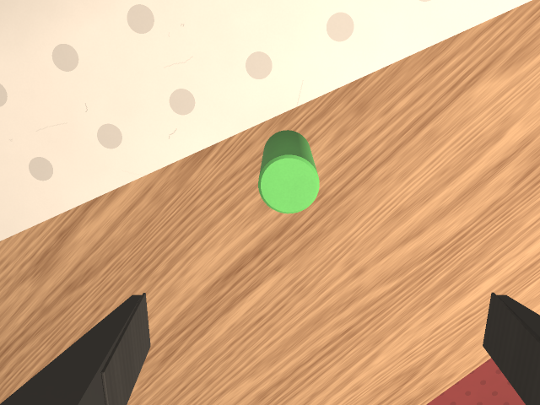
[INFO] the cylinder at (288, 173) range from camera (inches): 7
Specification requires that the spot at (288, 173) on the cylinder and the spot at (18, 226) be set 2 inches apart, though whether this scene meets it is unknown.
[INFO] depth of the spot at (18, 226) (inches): 10
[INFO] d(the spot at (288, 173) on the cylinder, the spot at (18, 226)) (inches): 6
